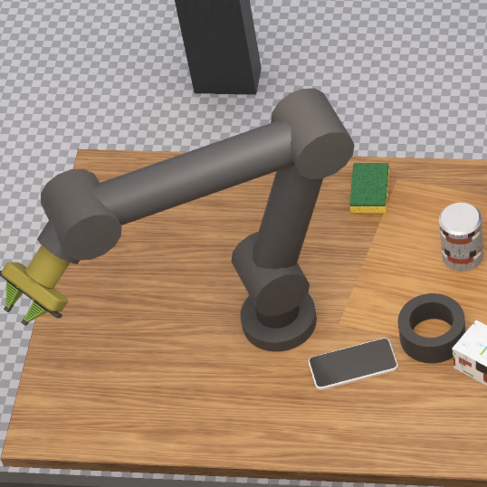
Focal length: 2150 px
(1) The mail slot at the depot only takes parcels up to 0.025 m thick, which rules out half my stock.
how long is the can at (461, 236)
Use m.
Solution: 0.13 m
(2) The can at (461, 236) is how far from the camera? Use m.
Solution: 3.73 m
